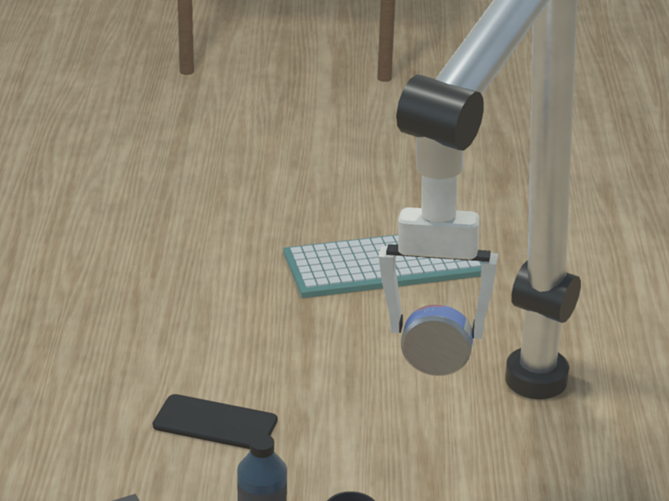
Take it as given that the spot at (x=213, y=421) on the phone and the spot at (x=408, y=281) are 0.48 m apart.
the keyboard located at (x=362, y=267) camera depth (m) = 2.73
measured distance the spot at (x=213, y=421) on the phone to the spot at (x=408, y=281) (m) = 0.48
